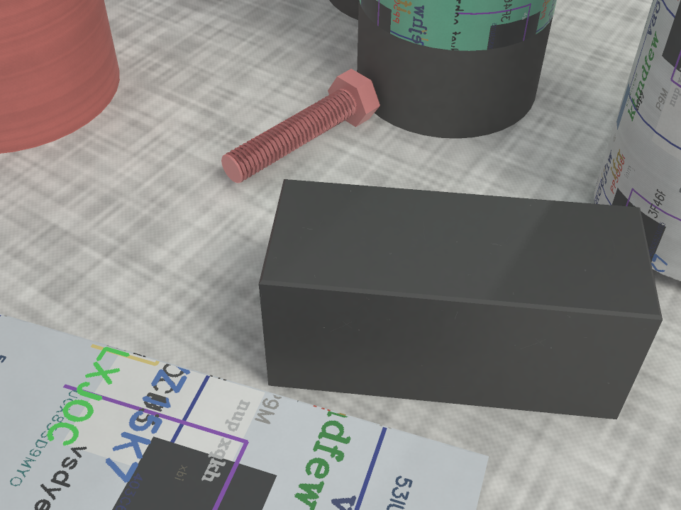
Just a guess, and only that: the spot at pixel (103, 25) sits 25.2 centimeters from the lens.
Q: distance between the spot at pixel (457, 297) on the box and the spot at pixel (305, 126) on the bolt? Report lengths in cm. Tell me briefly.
Straight line: 12.6 centimeters.
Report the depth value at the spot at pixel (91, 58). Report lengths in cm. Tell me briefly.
Somewhere near 32 centimeters.
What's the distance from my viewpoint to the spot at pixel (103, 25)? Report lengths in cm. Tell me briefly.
That's 32.6 centimeters.
